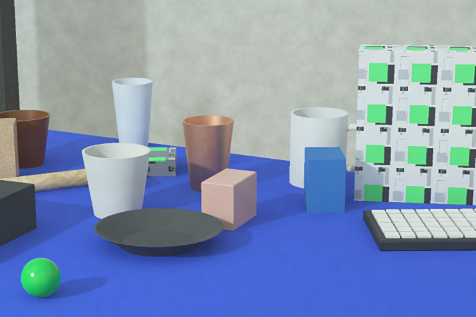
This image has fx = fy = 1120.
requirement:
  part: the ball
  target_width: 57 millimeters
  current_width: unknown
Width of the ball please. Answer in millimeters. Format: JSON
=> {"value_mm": 42}
